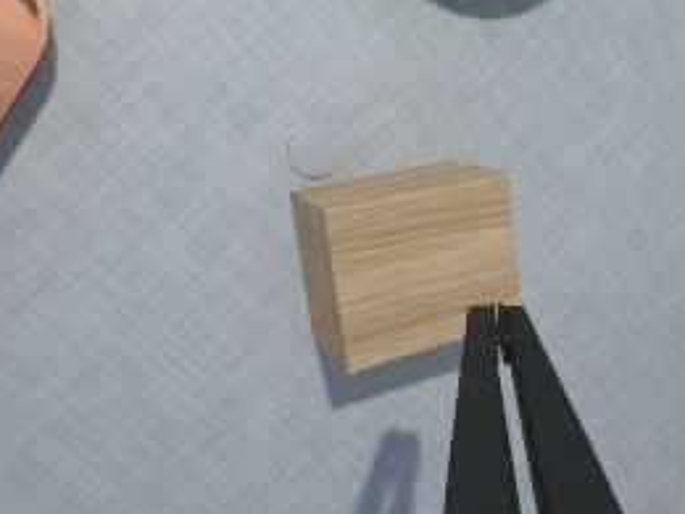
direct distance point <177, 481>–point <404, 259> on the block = 124 mm
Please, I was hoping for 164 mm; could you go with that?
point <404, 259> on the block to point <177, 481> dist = 124 mm
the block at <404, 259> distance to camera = 256 mm
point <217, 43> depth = 267 mm
